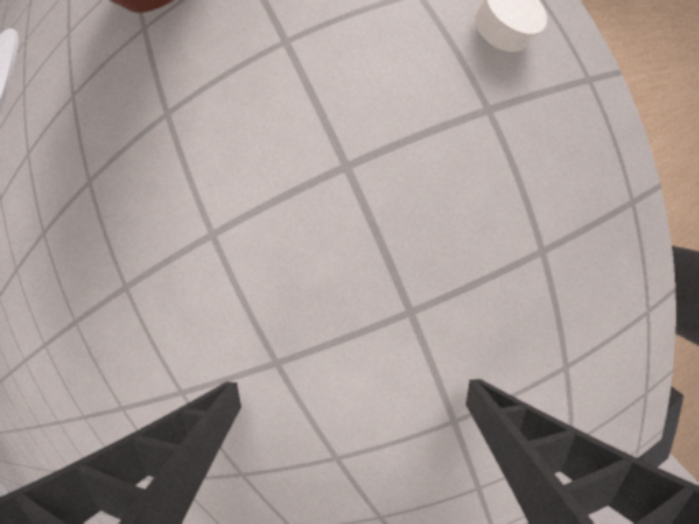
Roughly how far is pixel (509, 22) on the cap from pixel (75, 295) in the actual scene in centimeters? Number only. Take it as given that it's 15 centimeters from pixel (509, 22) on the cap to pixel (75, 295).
15
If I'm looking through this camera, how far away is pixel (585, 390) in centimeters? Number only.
7.2
